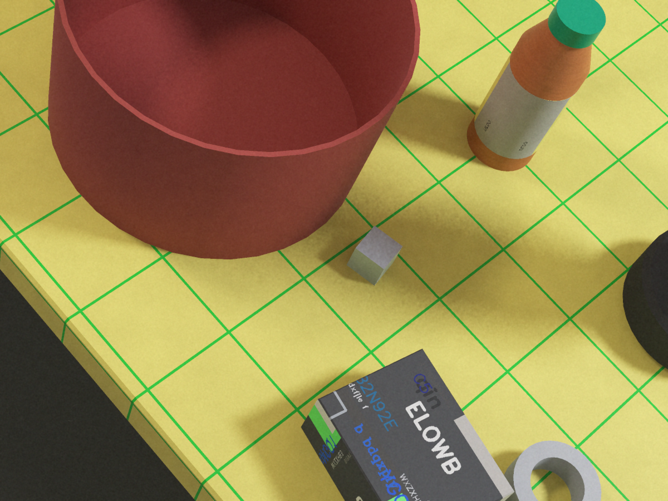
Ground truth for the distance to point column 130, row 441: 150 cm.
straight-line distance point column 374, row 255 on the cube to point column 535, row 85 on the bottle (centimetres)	13.1
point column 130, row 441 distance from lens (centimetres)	150
